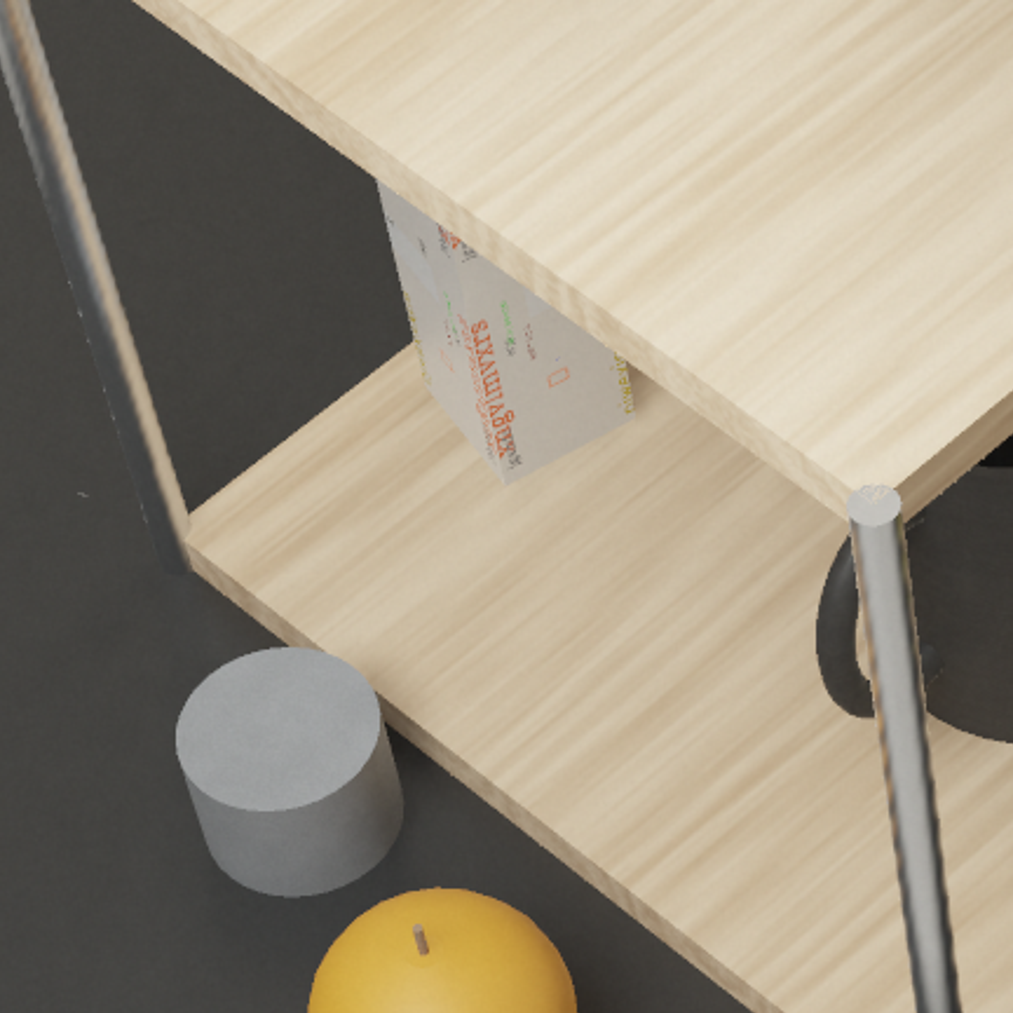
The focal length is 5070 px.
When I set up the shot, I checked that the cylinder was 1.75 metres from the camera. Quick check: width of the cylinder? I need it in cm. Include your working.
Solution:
Distance ≈ 175.0 cm (as stated)
Endpoints: (192, 801), (387, 743)
Size in pixels = √((387 - 192)² + (801 - 743)²) = 203 px
True size = distance × size in pixels / focal length = 175.0 × 203 / 5070 = 7.0 cm
